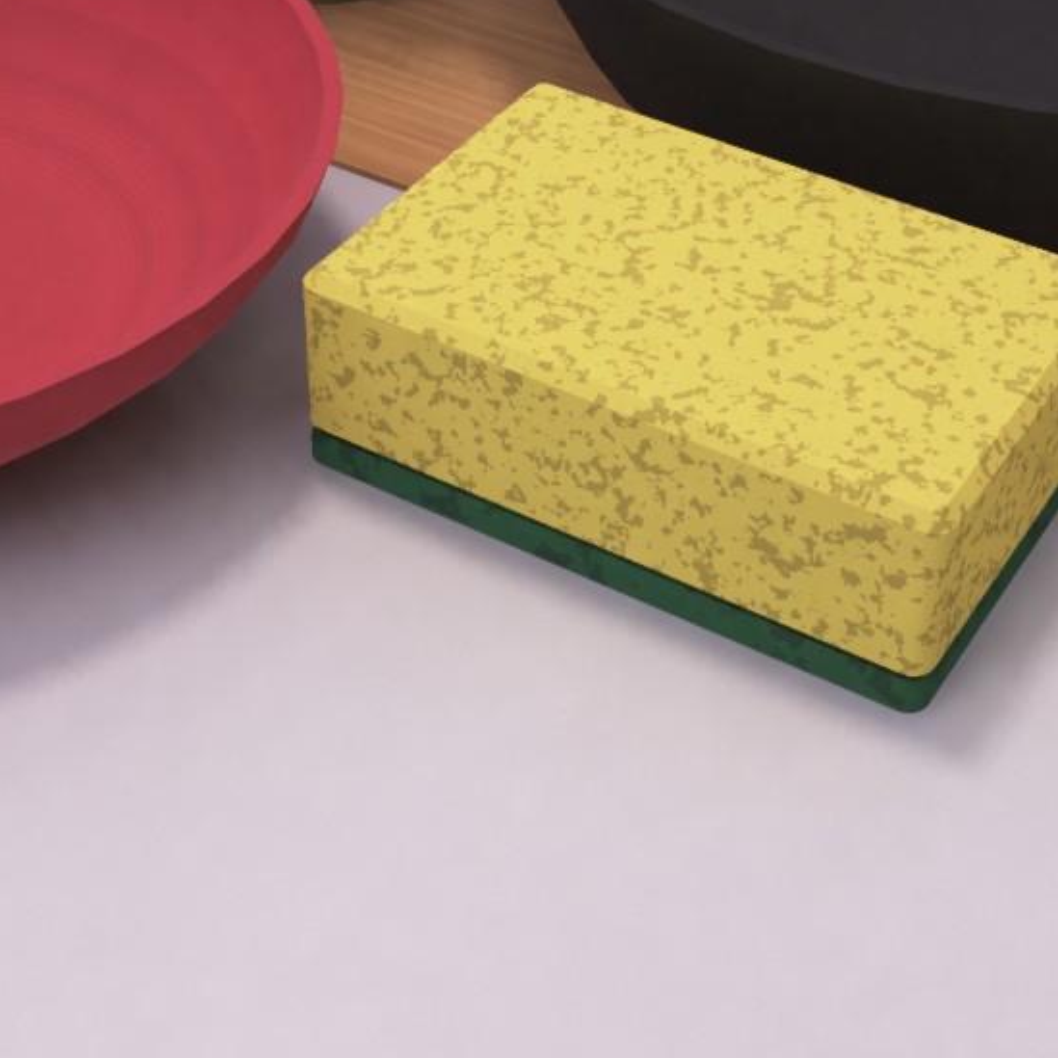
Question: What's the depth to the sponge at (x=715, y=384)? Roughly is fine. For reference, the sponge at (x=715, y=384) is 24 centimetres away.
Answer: 24 centimetres

